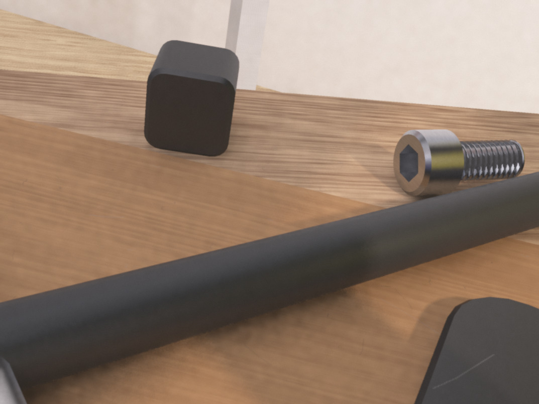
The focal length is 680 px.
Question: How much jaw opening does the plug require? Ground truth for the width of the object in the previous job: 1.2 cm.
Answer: 3.9 cm

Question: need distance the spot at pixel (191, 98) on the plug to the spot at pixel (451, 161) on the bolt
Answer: 12.1 cm

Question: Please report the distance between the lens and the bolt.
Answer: 30.9 cm

